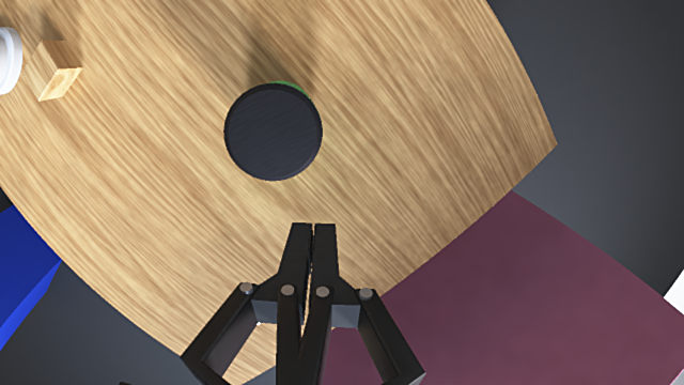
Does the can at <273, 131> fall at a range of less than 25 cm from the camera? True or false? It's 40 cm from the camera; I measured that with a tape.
false
